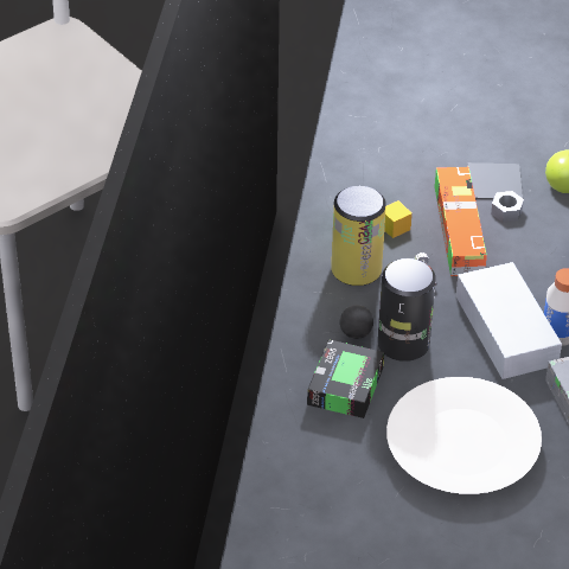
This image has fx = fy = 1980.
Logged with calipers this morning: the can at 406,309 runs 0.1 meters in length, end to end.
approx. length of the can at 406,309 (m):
0.1
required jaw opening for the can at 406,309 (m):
0.05
